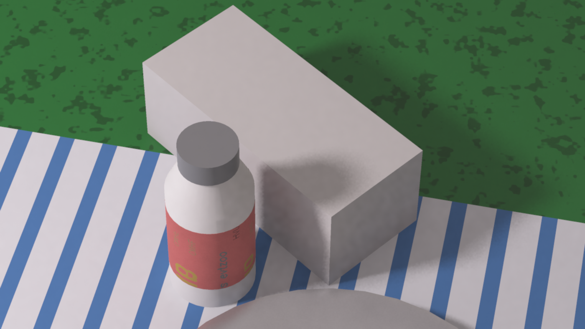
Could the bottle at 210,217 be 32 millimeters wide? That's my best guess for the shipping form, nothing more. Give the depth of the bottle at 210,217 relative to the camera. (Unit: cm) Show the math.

Actual span ≈ 4.4 cm
Edge pixels: (166, 215), (255, 213)
Span in the image = sqrt((255 - 166)^2 + (215 - 213)^2) = 89 px
Focal length ≈ 1860 px
Distance from the camera = focal length * actual span / span in the image = 1860 * 4.4 / 89 = 92.0 cm
